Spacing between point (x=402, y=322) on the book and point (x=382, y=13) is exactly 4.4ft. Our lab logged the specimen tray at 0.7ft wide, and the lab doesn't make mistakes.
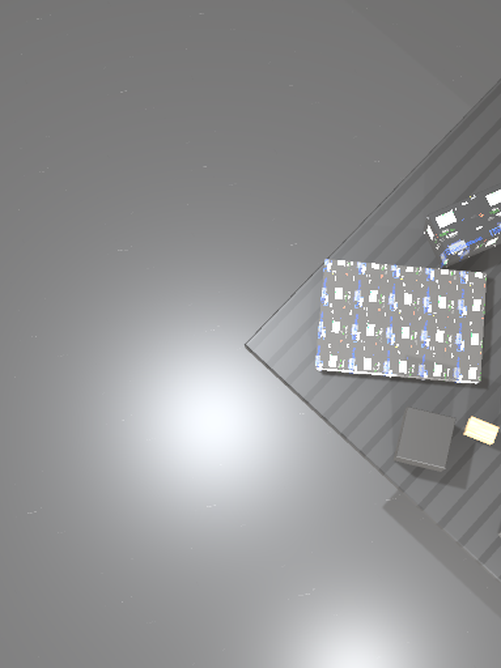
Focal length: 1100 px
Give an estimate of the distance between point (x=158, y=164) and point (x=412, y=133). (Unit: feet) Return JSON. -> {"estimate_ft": 2}
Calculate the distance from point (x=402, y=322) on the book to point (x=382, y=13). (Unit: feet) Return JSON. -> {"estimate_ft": 4.4}
